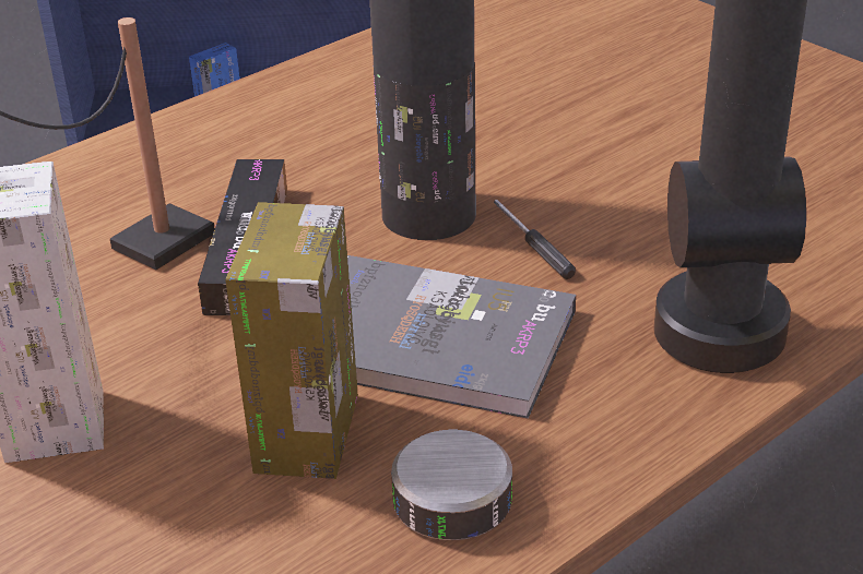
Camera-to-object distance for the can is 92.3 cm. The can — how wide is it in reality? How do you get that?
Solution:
Distance from the camera ≈ 92.3 cm (as stated)
Edges: (392, 485), (511, 485)
Apparent span = 511 - 392 = 119 px
Focal length ≈ 1400 px
Real span = distance from the camera × apparent span / focal length = 92.3 × 119 / 1400 = 7.8 cm
